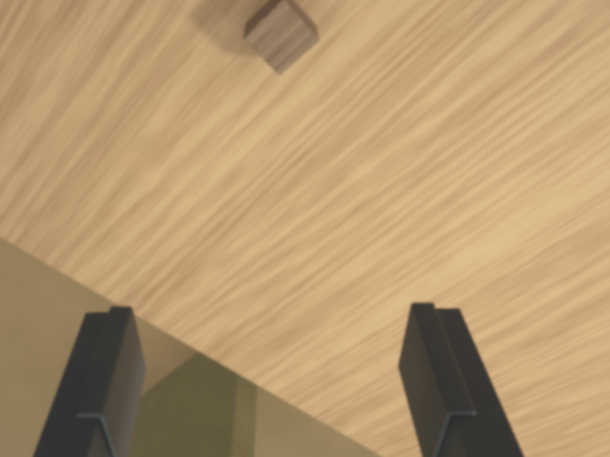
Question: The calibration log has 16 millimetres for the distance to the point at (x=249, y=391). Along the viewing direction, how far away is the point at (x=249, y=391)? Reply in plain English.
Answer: That 16 millimetres doesn't fit this picture. I'd estimate 1378 millimetres.

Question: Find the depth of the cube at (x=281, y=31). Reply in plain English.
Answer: That's 311 millimetres.

